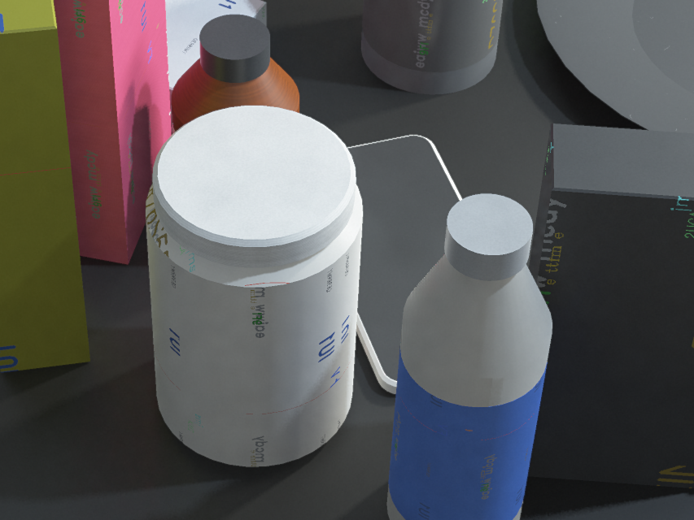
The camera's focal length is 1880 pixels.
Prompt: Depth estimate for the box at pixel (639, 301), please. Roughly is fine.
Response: Approx. 0.7 m

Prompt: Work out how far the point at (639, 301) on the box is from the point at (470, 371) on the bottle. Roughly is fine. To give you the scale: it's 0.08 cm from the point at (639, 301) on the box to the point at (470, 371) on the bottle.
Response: It looks closer to 0.08 m, so I'd double-check that 0.08 cm.

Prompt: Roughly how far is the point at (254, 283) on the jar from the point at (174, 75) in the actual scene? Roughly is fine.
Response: Approx. 0.24 m

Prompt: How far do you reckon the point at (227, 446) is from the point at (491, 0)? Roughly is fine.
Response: Approx. 0.28 m

